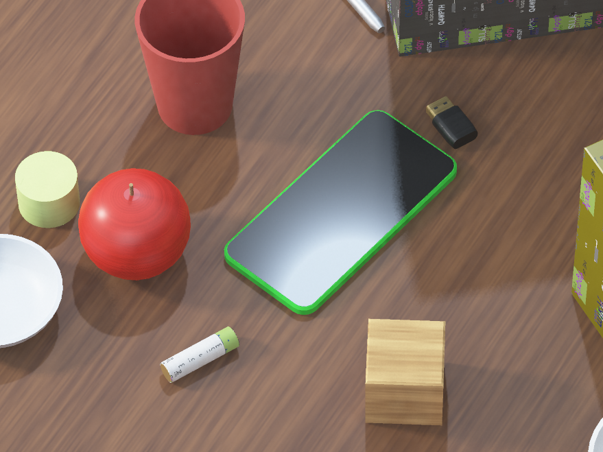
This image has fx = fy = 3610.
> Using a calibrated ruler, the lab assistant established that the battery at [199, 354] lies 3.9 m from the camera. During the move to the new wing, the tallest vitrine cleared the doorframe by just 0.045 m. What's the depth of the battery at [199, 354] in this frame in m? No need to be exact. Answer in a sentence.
It's 3.9 m away.
